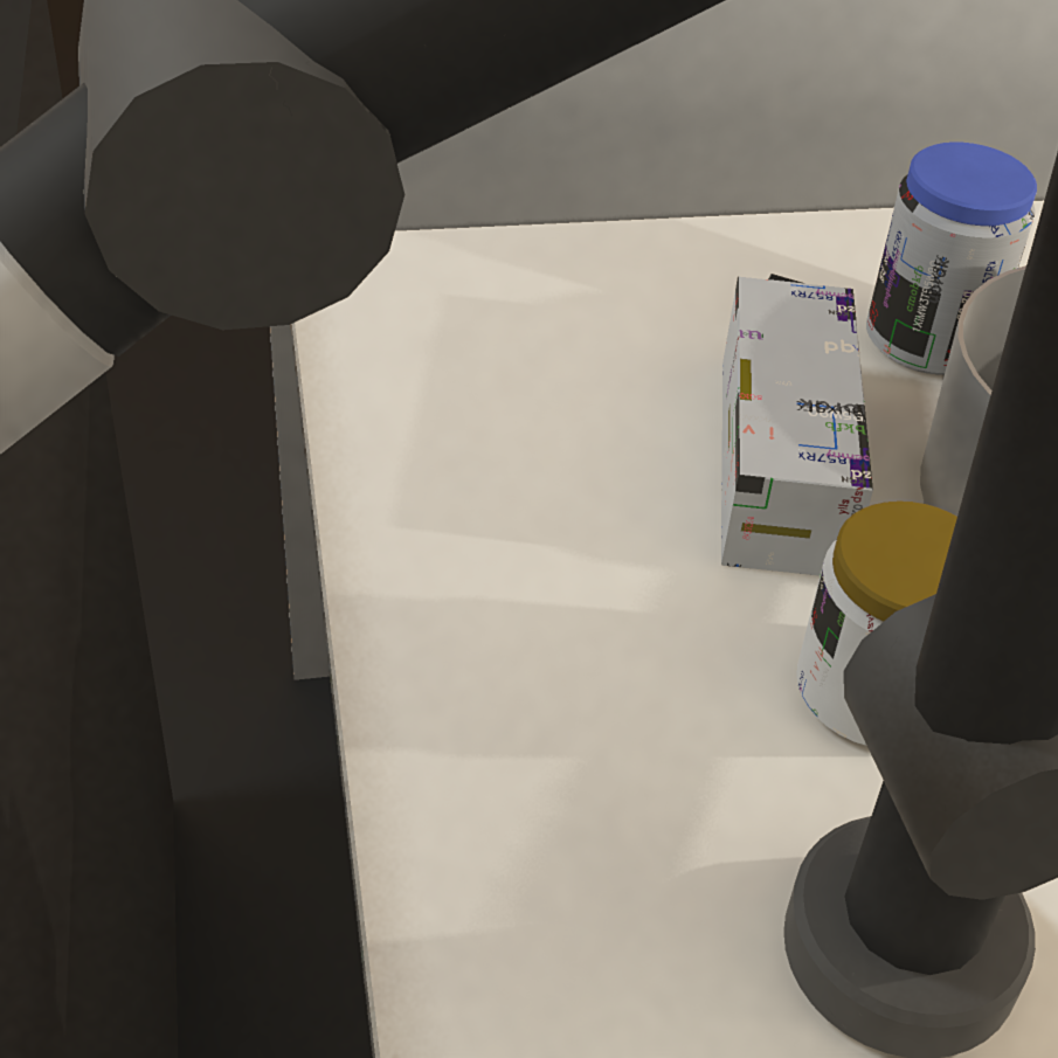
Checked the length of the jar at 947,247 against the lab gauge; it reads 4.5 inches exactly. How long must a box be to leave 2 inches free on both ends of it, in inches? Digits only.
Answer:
8.5
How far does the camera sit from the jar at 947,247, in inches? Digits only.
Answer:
29.4
